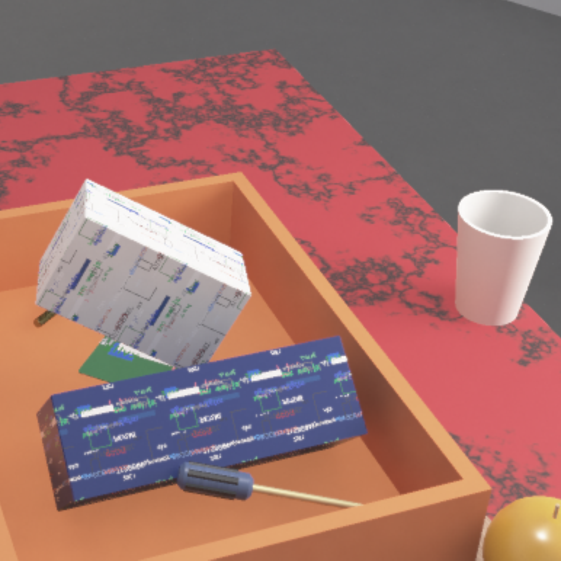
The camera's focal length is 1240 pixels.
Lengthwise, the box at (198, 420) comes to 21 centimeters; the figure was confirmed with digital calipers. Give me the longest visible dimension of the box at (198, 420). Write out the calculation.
Real size ≈ 21.0 cm (your figure)
No estimate is needed, so the answer is 21.0 cm.
